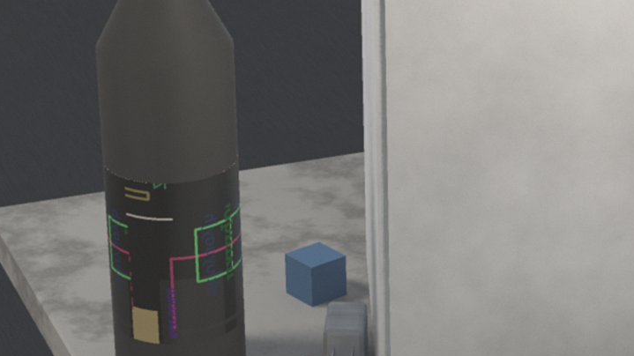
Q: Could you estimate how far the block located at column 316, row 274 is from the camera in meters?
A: 2.06
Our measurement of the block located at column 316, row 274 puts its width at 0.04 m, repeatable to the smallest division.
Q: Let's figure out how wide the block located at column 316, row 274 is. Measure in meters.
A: 0.04
